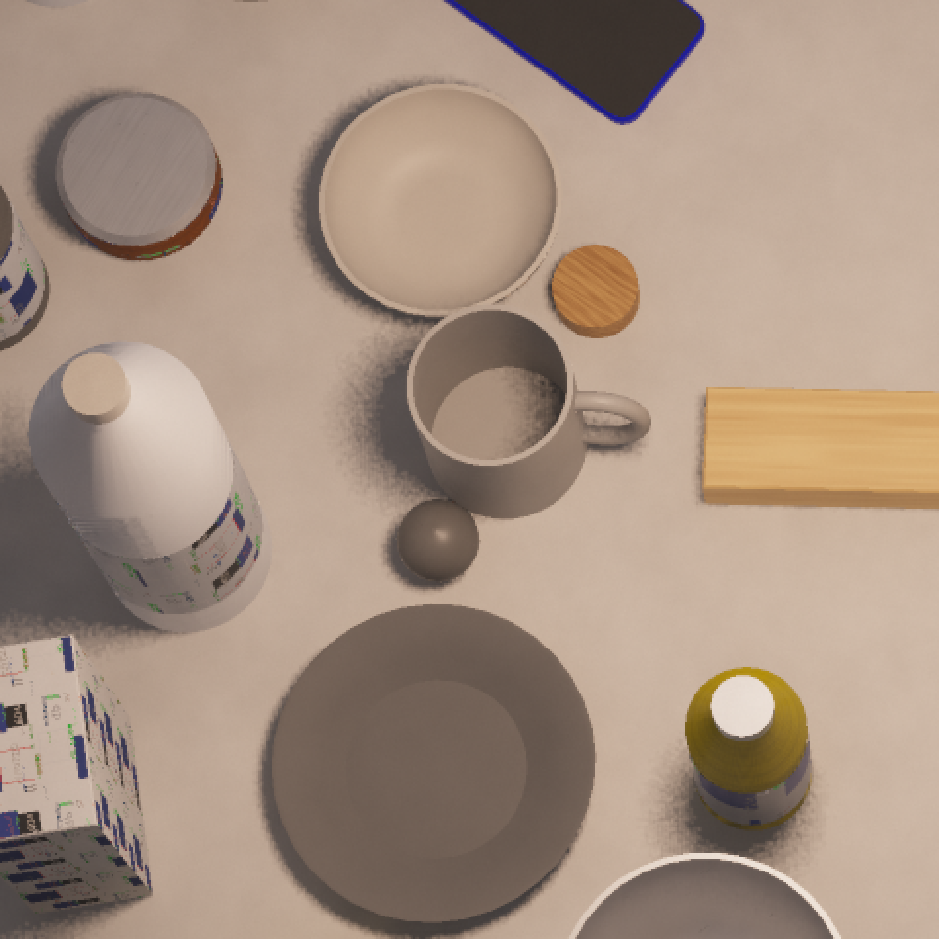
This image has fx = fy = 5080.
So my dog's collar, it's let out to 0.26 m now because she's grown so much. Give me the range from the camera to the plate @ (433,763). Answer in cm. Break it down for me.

Physical size ≈ 16.4 cm
Edge pixels: (319, 877), (546, 650)
Size in the image = √((546 - 319)² + (877 - 650)²) = 321 px
Distance = focal length × physical size / size in the image = 5080 × 16.4 / 321 = 259.5 cm
